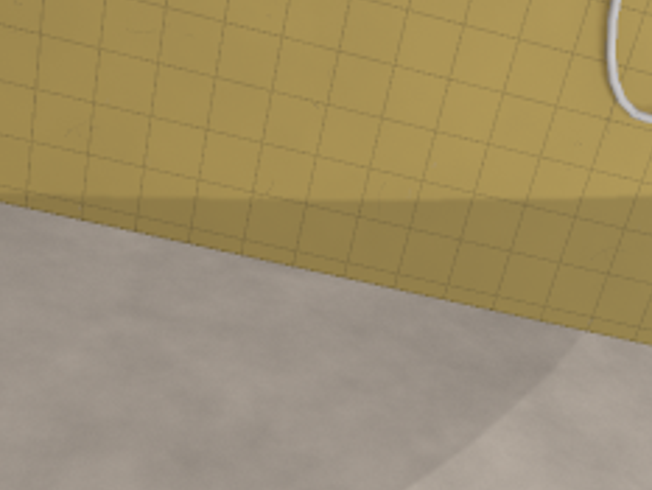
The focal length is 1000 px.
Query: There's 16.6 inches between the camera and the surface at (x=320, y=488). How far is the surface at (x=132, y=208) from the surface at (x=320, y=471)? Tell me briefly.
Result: The distance from the surface at (x=132, y=208) to the surface at (x=320, y=471) is 5.7 inches.
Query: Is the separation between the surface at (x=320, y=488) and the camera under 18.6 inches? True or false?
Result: True.
